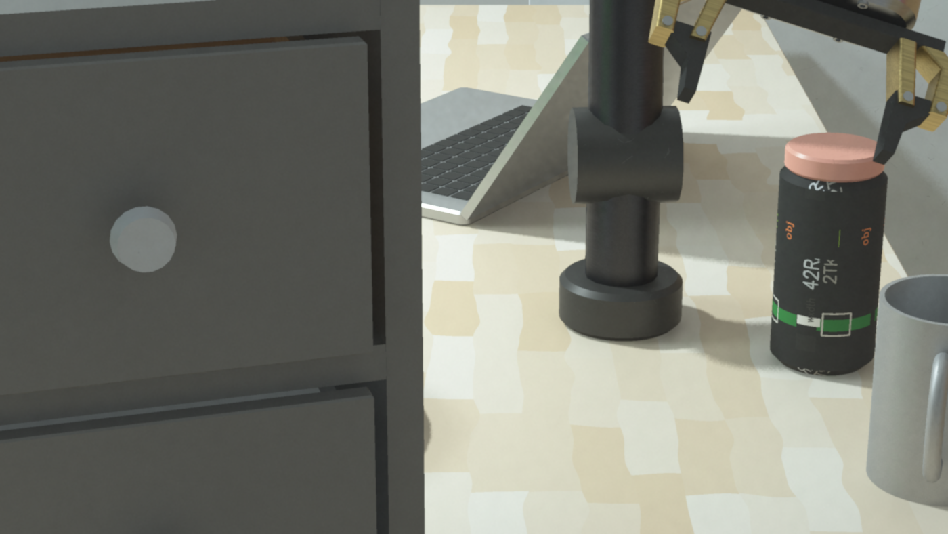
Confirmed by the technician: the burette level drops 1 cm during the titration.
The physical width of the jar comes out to 7 cm.
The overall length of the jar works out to 16 cm.
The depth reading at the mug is 114 cm.
